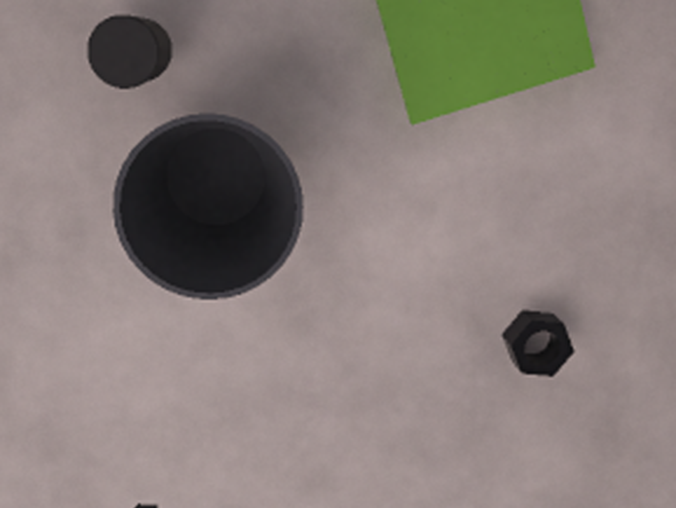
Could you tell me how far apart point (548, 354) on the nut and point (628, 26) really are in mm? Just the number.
187
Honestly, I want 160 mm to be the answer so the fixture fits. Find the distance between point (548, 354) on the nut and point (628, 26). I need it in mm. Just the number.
187
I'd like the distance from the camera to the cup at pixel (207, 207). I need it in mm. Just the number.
443
